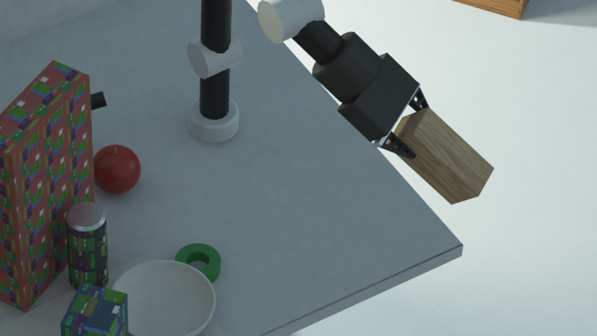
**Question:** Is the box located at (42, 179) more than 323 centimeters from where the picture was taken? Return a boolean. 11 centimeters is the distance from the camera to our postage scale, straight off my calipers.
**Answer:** false

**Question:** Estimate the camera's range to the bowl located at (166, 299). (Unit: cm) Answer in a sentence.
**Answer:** The distance from the camera to the bowl located at (166, 299) is 275 centimeters.

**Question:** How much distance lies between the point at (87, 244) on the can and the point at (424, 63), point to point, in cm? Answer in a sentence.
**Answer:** Measured in 3D, the distance from the point at (87, 244) on the can to the point at (424, 63) is 153 centimeters.

